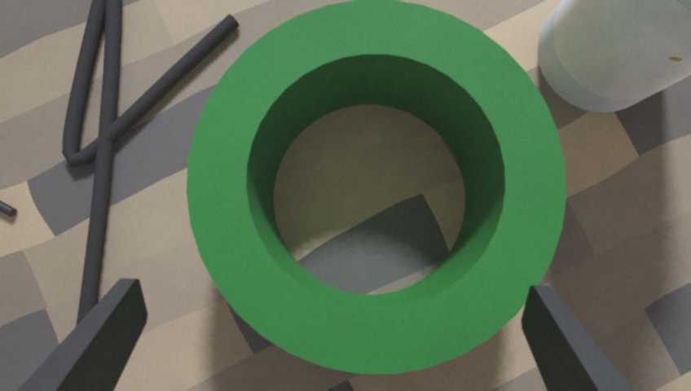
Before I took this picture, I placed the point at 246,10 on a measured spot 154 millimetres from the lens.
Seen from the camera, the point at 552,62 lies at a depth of 142 millimetres.
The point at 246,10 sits 154 millimetres from the camera.
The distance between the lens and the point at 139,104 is 145 millimetres.
